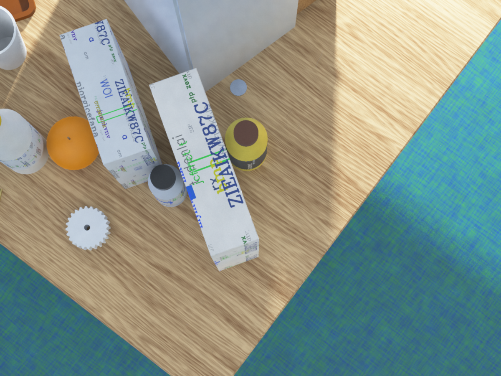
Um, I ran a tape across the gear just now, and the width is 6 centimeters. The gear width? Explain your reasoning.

Real size = 6.0 cm (from the question)
So the width is 6.0 cm.
